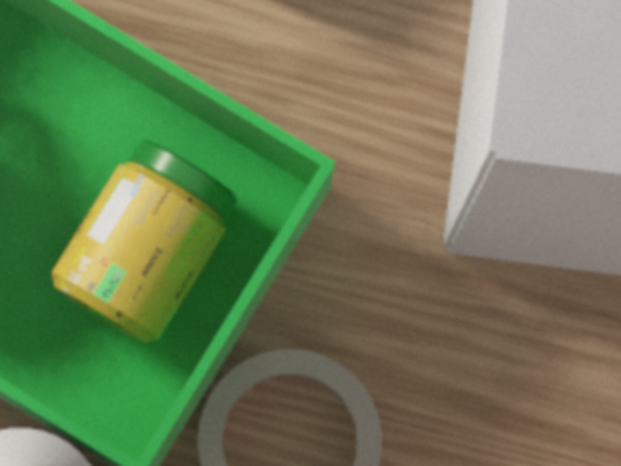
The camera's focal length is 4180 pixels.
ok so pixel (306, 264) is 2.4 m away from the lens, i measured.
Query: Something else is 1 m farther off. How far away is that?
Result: 3.4 m
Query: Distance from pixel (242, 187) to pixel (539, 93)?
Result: 0.46 m
